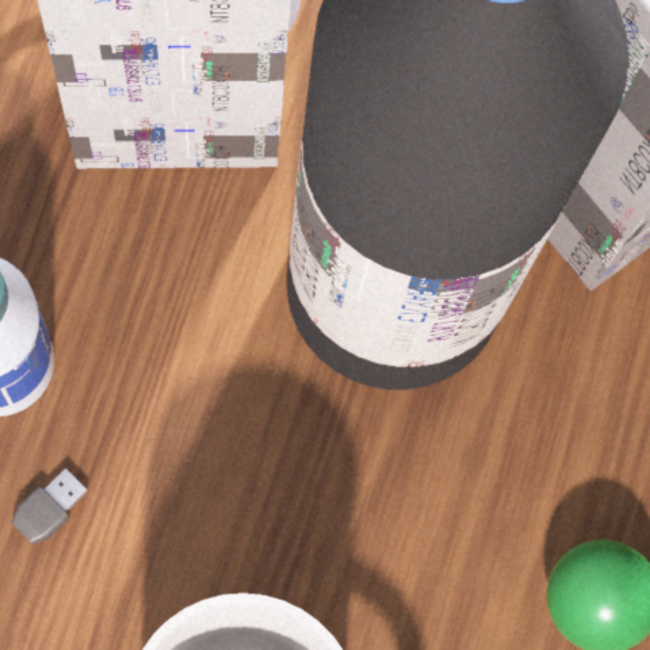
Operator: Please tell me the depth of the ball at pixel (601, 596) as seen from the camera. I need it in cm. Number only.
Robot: 65.3
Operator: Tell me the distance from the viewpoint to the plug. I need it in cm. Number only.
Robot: 69.5
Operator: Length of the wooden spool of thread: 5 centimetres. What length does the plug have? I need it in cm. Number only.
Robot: 2.9
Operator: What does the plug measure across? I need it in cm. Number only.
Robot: 1.7
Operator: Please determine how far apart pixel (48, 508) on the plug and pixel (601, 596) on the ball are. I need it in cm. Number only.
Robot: 21.1
